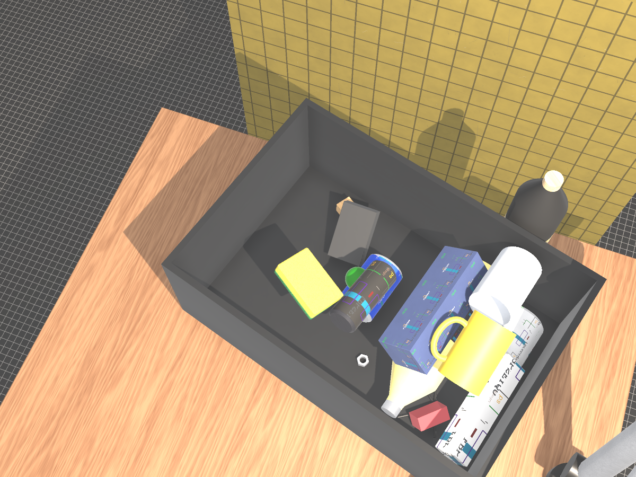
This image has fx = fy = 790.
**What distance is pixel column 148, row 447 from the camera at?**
I'd estimate 138 cm.

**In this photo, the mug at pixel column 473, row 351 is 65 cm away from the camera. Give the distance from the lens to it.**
Depth: 65 cm.

